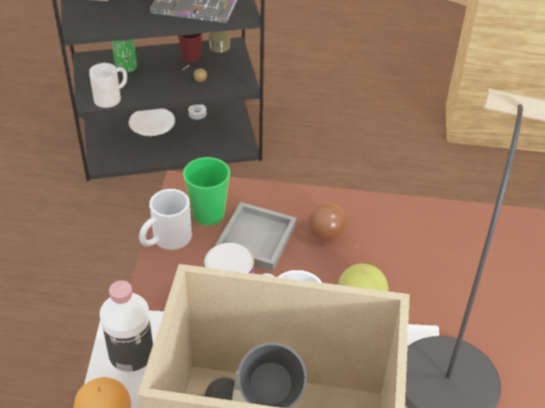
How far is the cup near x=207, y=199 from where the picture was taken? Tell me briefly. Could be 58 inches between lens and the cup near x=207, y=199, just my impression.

Around 53.4 inches.

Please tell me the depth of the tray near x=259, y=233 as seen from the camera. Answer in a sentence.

I'd estimate 55.1 inches.

